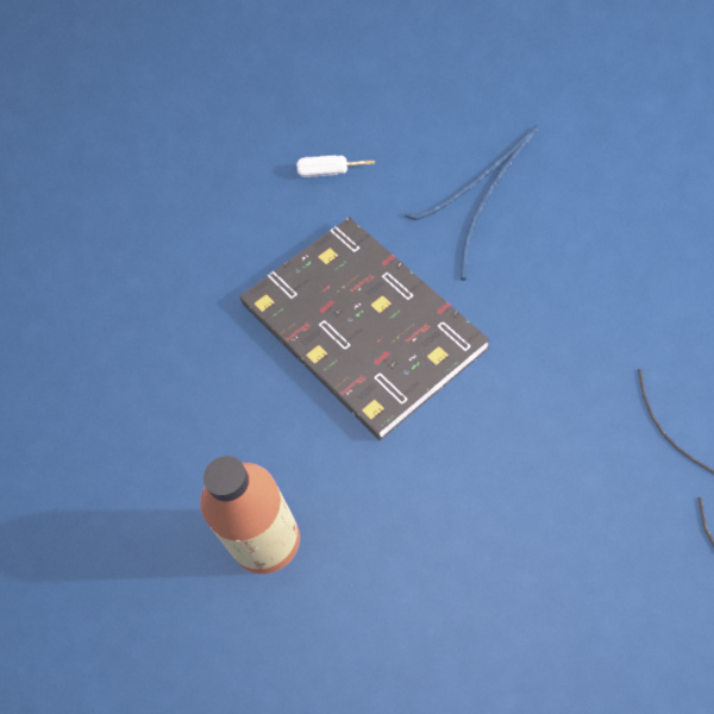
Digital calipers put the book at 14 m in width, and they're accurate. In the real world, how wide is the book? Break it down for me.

14 m can't be right, so I'll go by the picture.
Depth ≈ 85.3 cm
Edges: (313, 373), (413, 272)
Size in pixels = sqrt((413 - 313)^2 + (373 - 272)^2) = 142 px
Focal length ≈ 890 px
Physical size = depth * size in pixels / focal length = 85.3 * 142 / 890 = 13.6 cm
